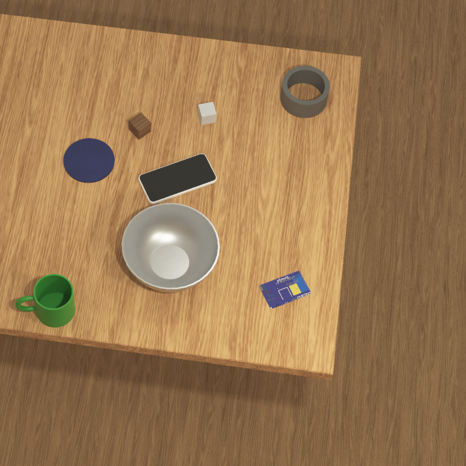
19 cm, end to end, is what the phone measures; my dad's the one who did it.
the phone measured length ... 19 cm
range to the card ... 349 cm
